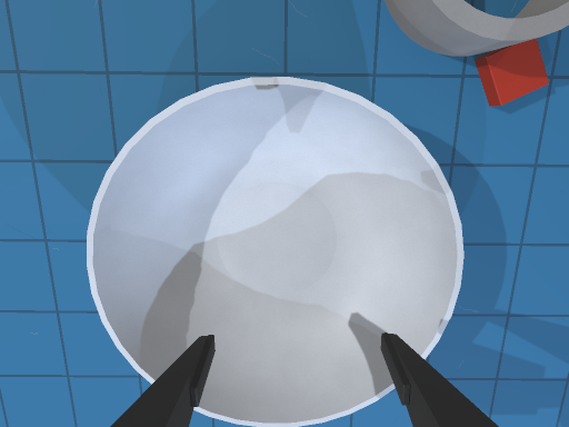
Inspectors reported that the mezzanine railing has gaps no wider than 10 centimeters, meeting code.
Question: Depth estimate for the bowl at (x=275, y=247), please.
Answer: 22.8 centimeters

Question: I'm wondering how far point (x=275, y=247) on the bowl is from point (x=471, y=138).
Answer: 12.8 centimeters

